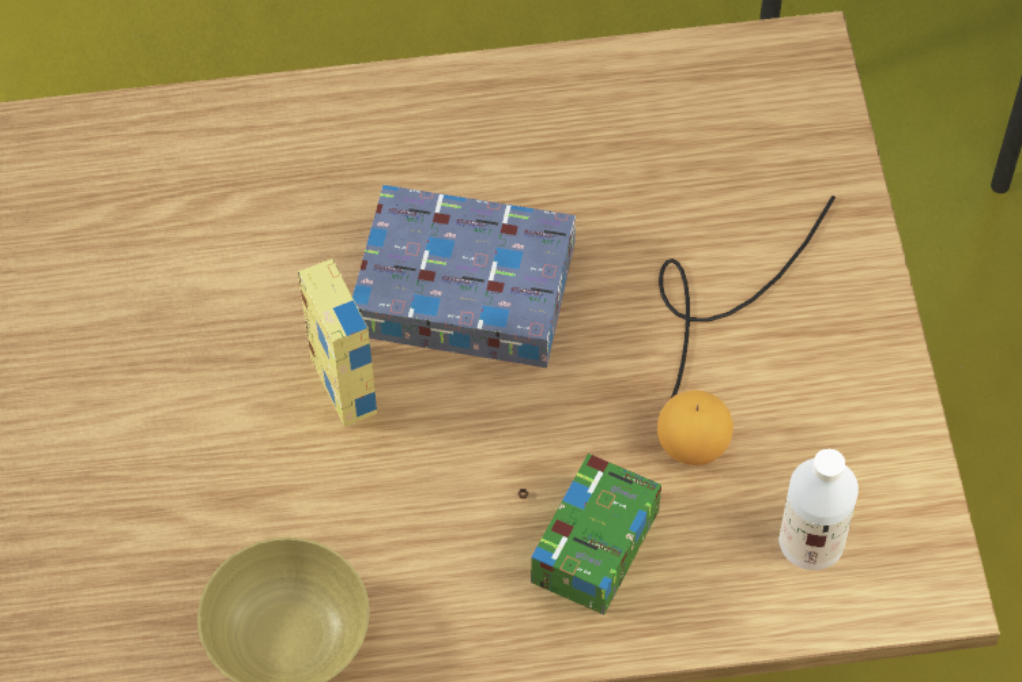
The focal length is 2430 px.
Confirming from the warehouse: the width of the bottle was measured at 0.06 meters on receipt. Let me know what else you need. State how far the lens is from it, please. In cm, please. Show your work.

Real span ≈ 6.0 cm (your figure)
Opposite edges: (786, 502), (850, 516)
Span in the image = √((850 - 786)² + (516 - 502)²) = 66 px
Distance = focal length · real span / span in the image = 2430 · 6.0 / 66 = 220.9 cm
